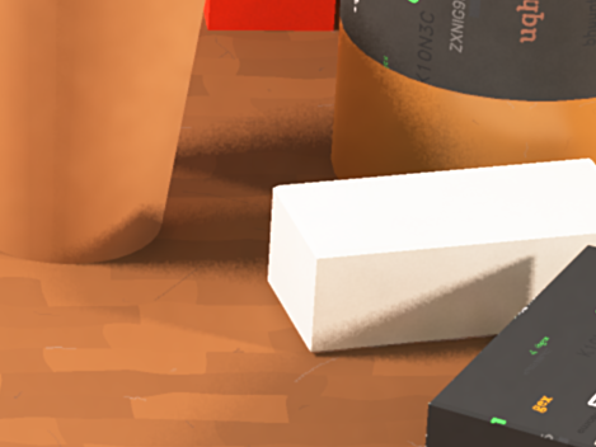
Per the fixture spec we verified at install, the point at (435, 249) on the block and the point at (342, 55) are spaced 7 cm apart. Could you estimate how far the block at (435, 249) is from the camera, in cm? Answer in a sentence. The depth is 111 cm.
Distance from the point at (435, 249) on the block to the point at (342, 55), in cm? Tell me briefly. 7 cm
